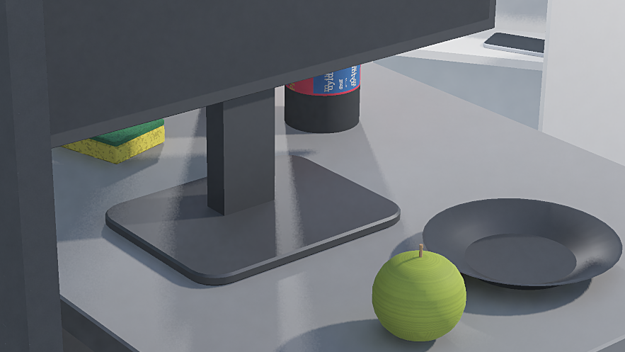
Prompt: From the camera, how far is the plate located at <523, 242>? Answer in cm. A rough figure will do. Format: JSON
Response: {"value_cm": 134}

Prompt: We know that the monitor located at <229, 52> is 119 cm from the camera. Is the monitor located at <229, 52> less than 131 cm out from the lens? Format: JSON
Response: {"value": true}

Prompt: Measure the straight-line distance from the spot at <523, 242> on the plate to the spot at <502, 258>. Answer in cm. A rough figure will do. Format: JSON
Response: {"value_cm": 3}

